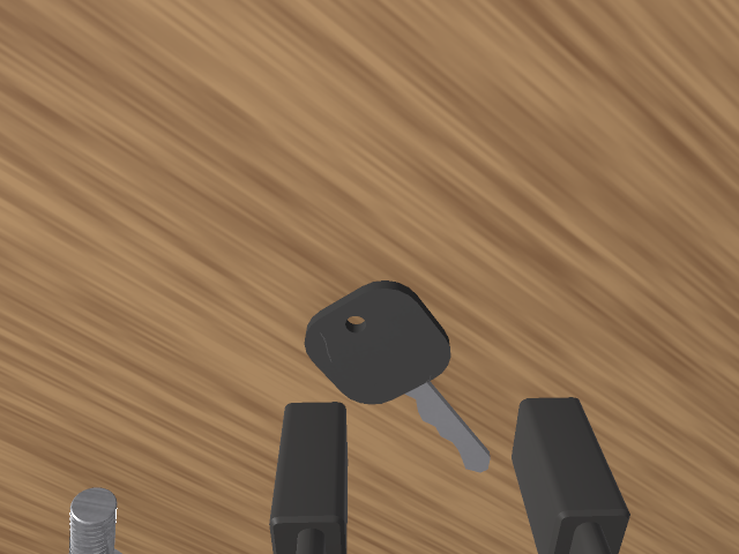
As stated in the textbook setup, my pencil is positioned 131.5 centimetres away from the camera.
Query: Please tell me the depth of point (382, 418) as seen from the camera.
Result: 14 centimetres.
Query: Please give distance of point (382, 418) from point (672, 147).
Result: 7.9 centimetres.
